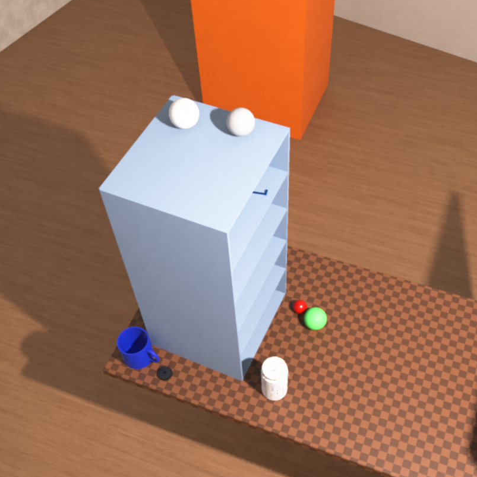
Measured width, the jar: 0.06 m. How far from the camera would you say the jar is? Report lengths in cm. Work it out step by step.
Real span ~ 6.0 cm (given)
Edges: (261, 378), (287, 378)
Apparent span = 287 - 261 = 26 px
Focal length ~ 630 px
Depth = focal length * real span / apparent span = 630 * 6.0 / 26 = 145.4 cm
